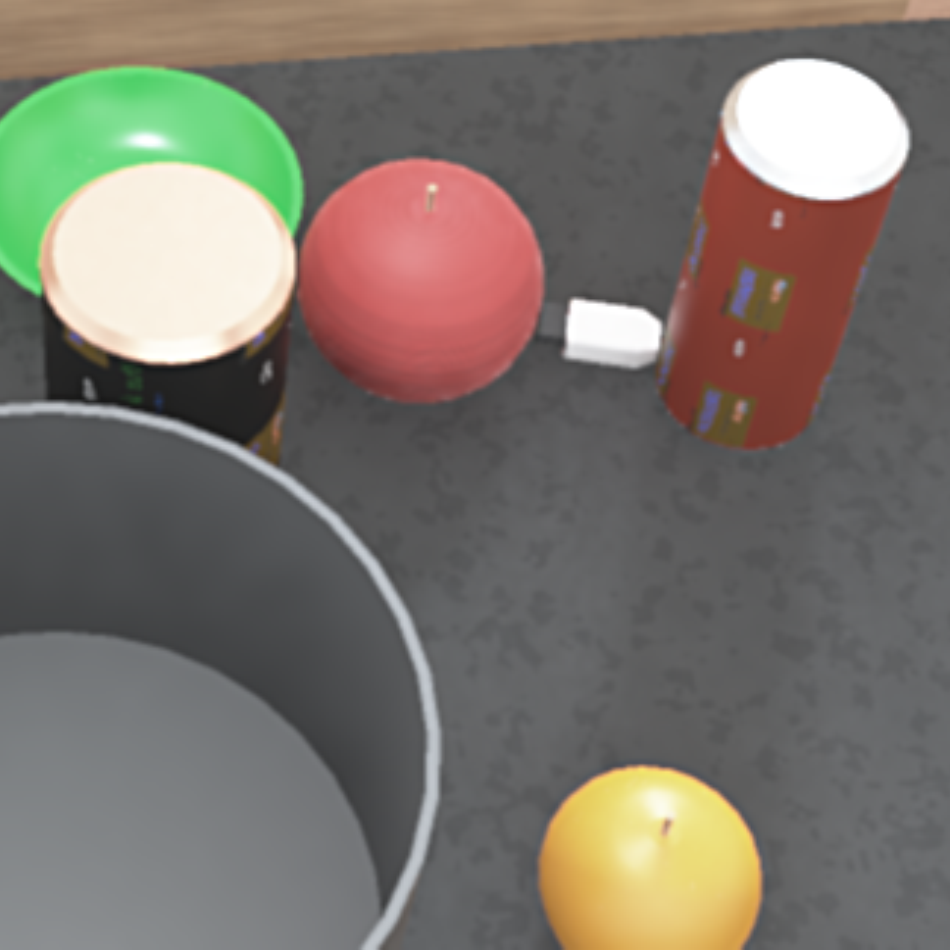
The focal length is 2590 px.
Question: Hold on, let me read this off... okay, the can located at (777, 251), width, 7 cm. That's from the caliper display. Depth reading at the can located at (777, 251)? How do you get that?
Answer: Real span = 7.0 cm (as stated)
Opposite edges: (691, 234), (862, 278)
Apparent span = √((862 − 691)² + (278 − 234)²) = 177 px
Depth = focal length × real span ÷ apparent span = 2590 × 7.0 ÷ 177 = 102.4 cm
